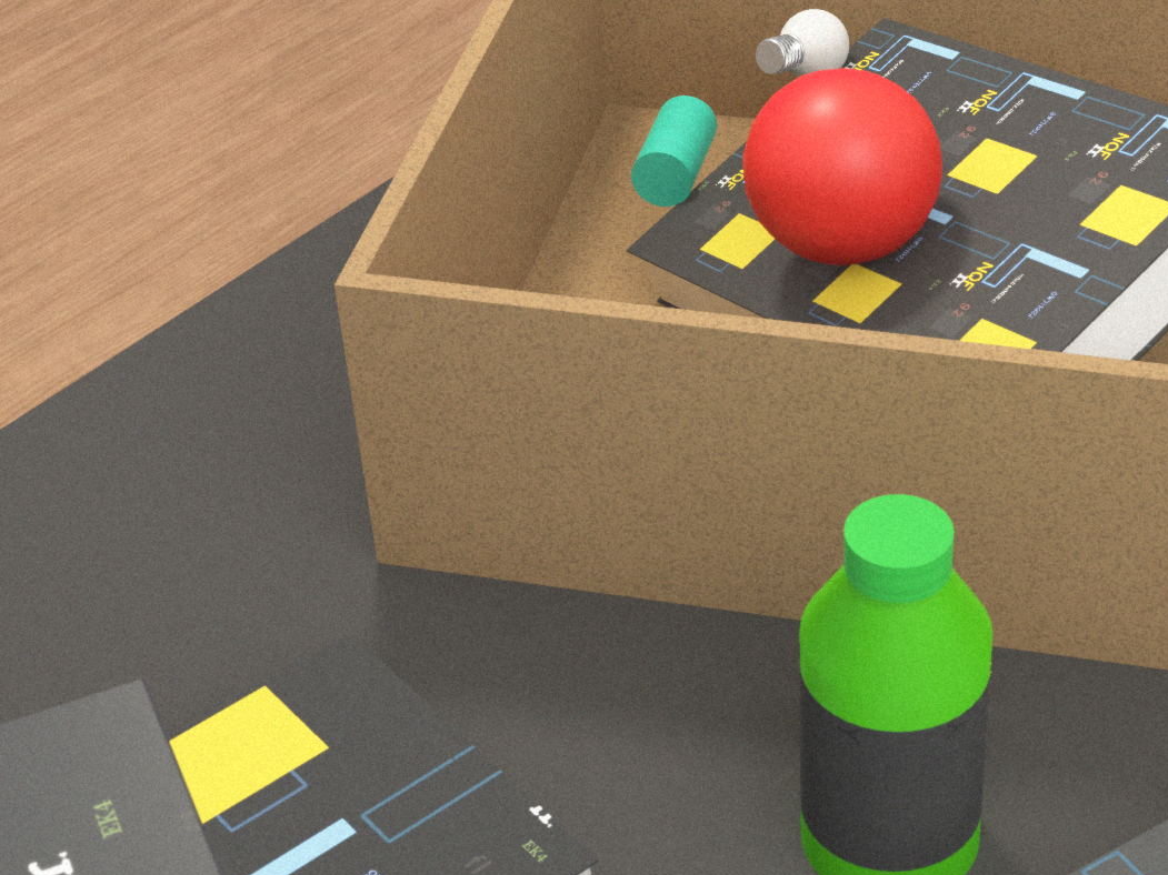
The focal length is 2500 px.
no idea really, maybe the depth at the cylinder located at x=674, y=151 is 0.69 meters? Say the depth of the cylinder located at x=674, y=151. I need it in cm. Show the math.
Actual span ~ 2.3 cm
Opposite edges: (647, 138), (701, 164)
Apparent span = sqrt((701 - 647)**2 + (164 - 138)**2) = 60 px
Distance = focal length * actual span / apparent span = 2500 * 2.3 / 60 = 95.8 cm
